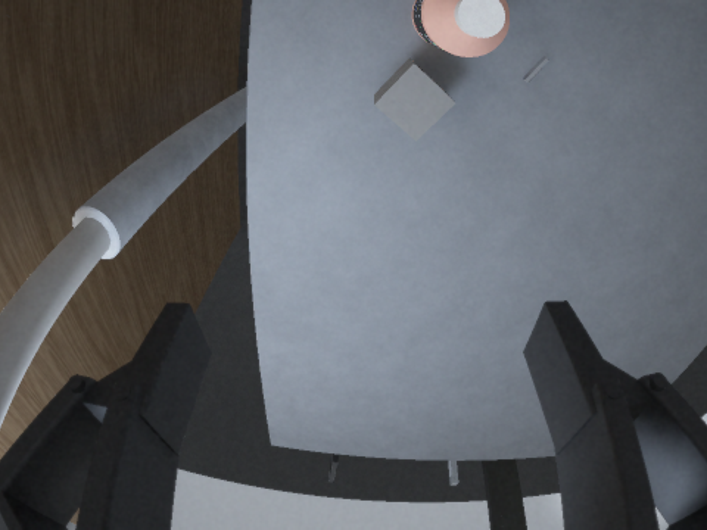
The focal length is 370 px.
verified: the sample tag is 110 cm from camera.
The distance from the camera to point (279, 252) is 46.3 cm.
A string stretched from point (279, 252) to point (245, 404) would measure 239 cm.
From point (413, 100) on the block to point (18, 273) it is 56.3 cm.
